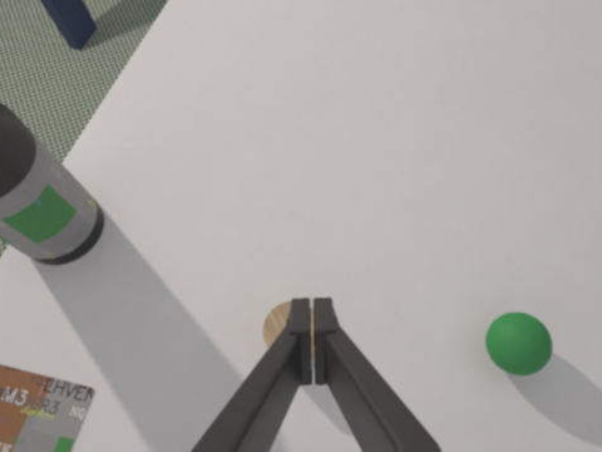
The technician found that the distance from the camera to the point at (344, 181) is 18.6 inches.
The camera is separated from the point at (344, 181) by 18.6 inches.
